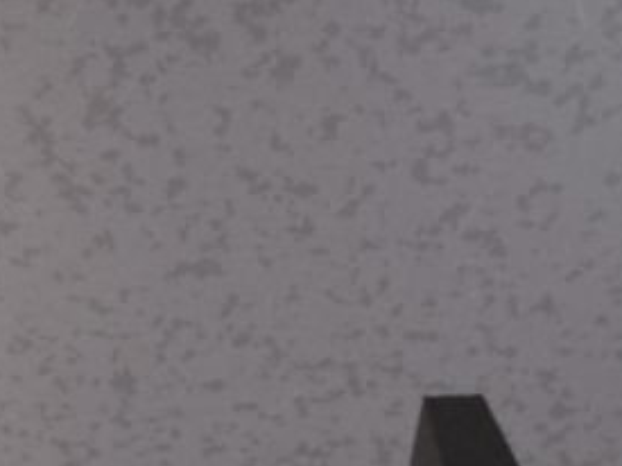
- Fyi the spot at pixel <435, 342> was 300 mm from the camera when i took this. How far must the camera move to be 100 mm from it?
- 200 mm
